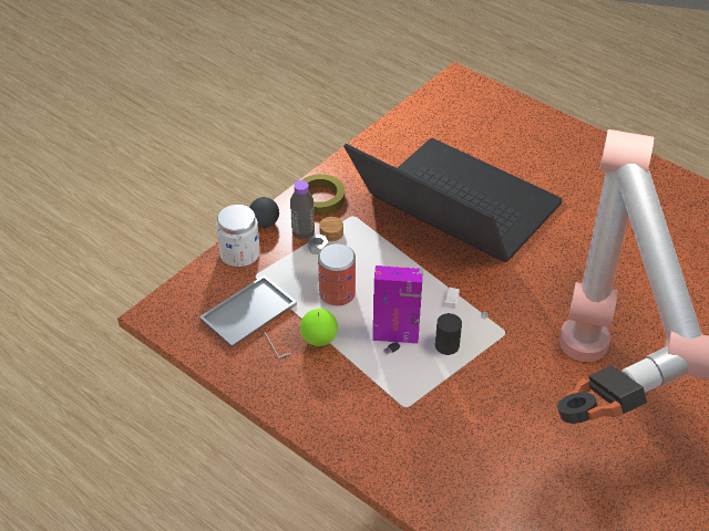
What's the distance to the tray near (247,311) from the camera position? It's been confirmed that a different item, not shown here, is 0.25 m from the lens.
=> 2.15 m
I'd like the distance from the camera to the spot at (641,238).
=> 1.81 m
